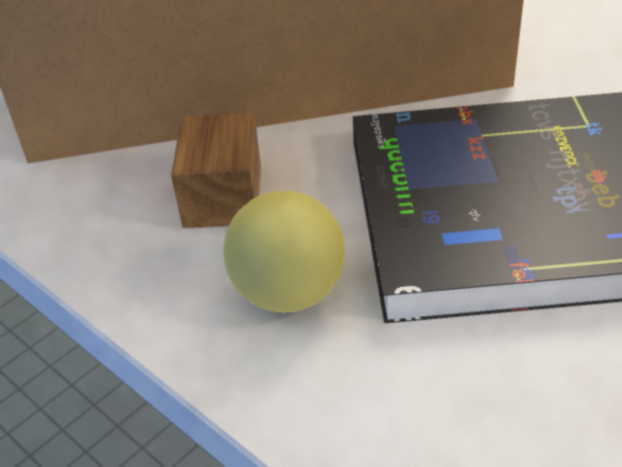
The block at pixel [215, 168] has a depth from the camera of 438 mm.
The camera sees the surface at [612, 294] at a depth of 406 mm.
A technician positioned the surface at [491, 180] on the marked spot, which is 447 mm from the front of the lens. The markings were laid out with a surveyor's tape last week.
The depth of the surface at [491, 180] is 447 mm.
